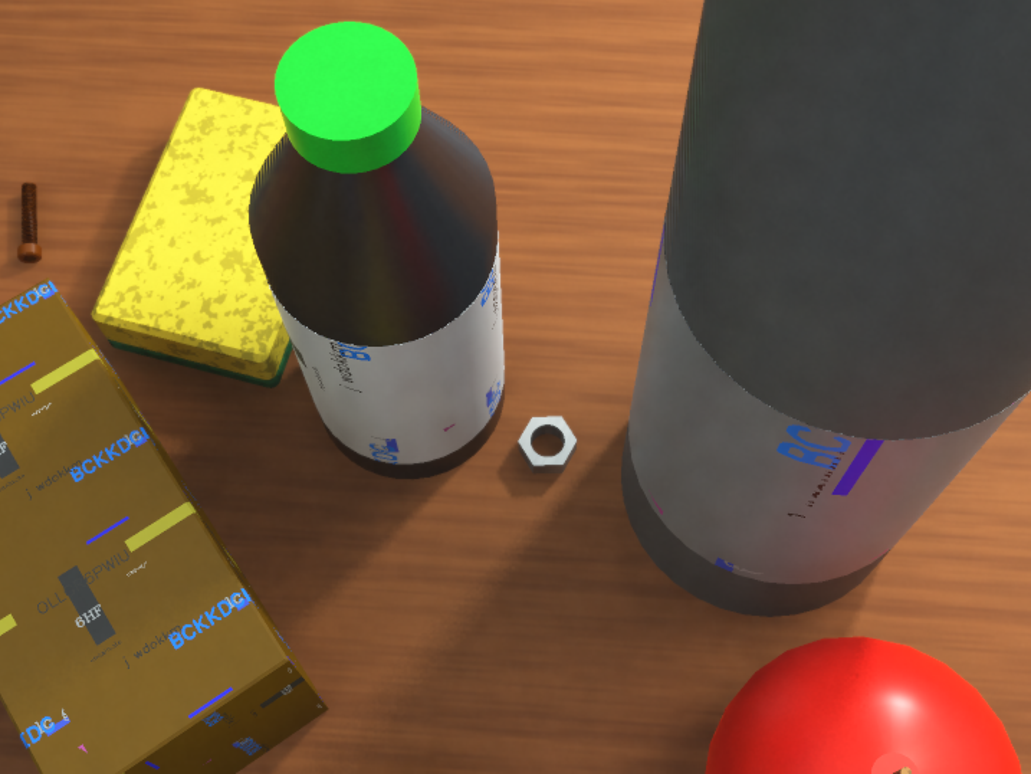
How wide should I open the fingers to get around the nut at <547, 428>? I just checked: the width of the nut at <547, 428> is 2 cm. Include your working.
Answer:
Real span ≈ 2.0 cm (as stated)
Answer: 2.0 cm
